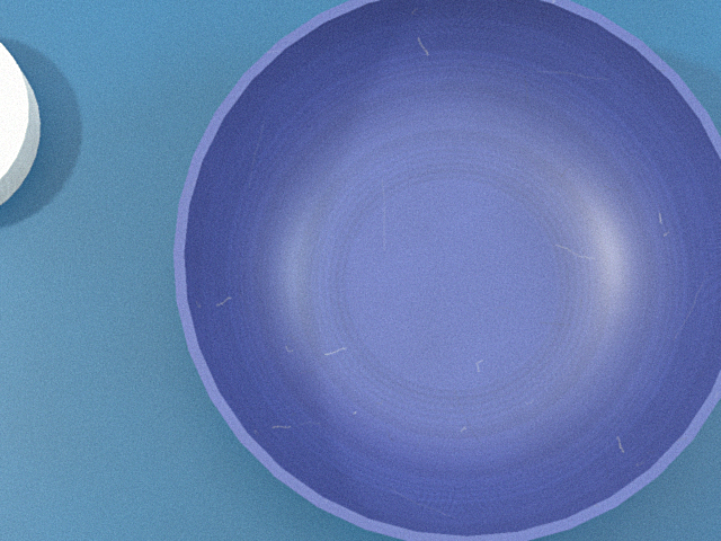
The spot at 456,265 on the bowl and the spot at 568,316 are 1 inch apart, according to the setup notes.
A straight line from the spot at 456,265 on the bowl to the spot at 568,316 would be 1 inch long.
